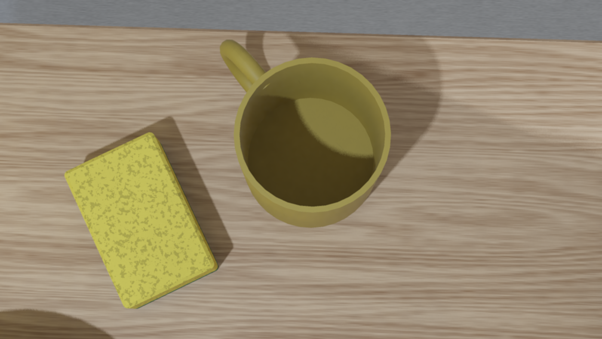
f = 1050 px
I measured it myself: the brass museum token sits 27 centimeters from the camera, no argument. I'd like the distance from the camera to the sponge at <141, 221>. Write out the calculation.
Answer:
Real size ~ 8.9 cm
Endpoints: (108, 151), (173, 291)
Size in pixels = sqrt((173 - 108)**2 + (291 - 151)**2) = 154 px
Distance from the camera = focal length * real size / size in pixels = 1050 * 8.9 / 154 = 60.7 cm
